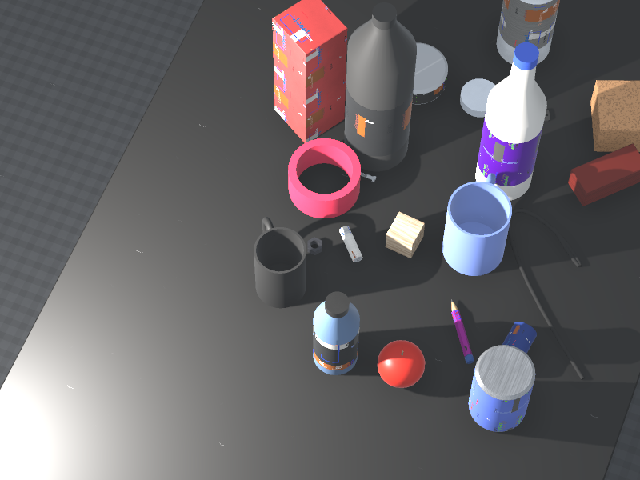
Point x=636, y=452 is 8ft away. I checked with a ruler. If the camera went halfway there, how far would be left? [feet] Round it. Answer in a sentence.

That comes to 4ft.

